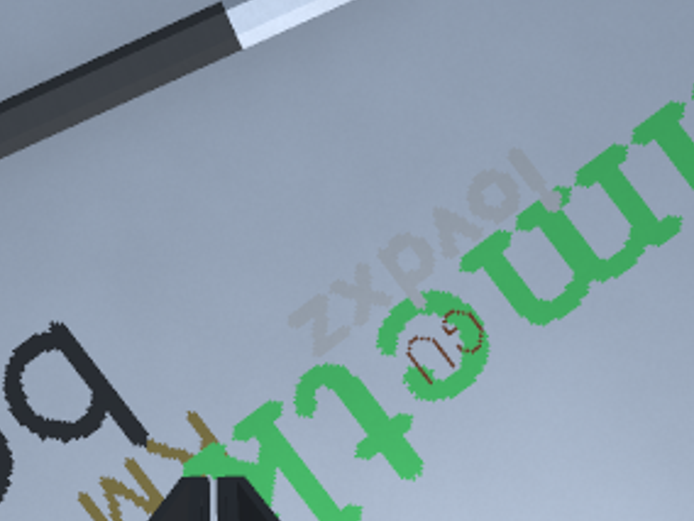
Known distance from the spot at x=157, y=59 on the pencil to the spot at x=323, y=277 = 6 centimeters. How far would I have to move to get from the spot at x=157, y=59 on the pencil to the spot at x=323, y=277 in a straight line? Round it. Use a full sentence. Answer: A string stretched from the spot at x=157, y=59 on the pencil to the spot at x=323, y=277 would measure 6 centimeters.
